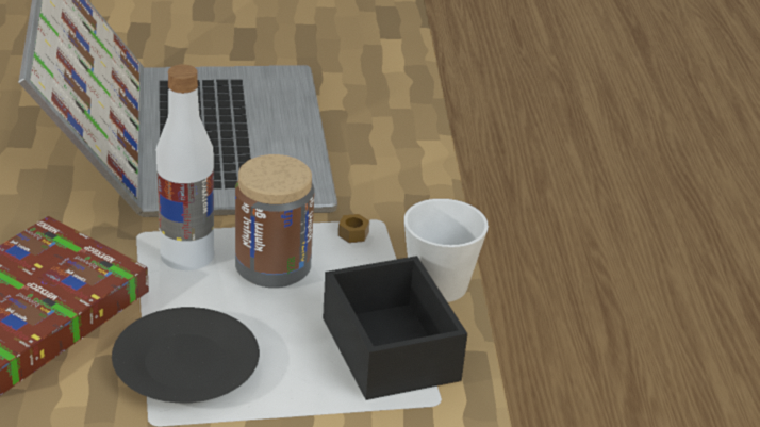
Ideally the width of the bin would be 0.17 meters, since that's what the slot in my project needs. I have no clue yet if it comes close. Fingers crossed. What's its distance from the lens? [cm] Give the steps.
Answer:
Real size ≈ 12.7 cm
Opposite edges: (333, 338), (453, 314)
Size in the image = √((453 − 333)² + (338 − 314)²) = 122 px
Focal length ≈ 1340 px
Depth = focal length × real size / size in the image = 1340 × 12.7 / 122 = 139.5 cm
